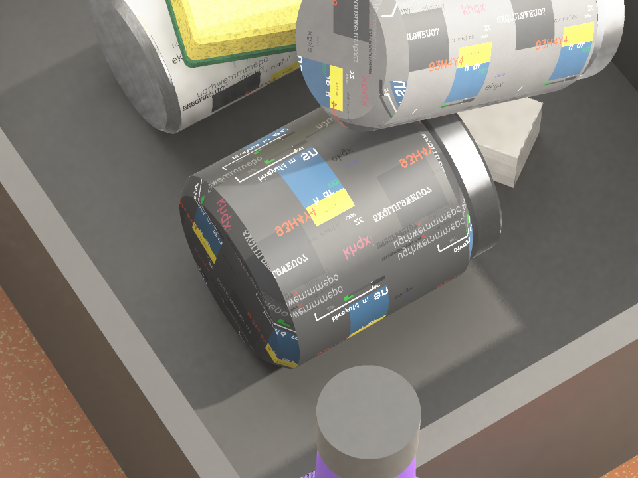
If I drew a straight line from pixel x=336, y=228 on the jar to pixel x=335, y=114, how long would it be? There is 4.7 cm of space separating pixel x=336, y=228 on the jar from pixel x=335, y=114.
4.7 cm
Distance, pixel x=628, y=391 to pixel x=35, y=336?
25.7 cm
